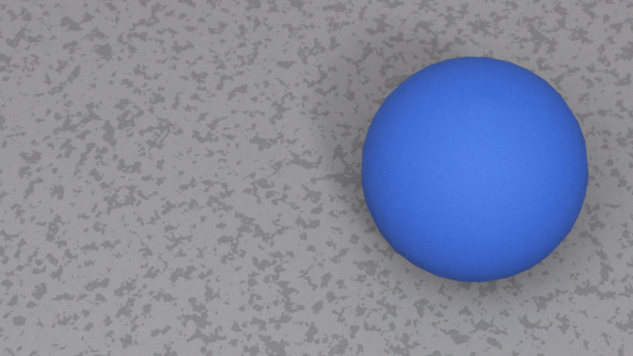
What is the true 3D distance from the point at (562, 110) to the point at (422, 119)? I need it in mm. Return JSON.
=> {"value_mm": 35}
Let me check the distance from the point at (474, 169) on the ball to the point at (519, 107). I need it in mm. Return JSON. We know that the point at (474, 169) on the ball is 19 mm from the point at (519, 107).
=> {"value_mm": 19}
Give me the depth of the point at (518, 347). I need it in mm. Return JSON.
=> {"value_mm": 297}
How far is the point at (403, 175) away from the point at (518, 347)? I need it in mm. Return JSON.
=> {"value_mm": 60}
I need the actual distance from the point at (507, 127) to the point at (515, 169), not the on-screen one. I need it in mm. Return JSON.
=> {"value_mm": 10}
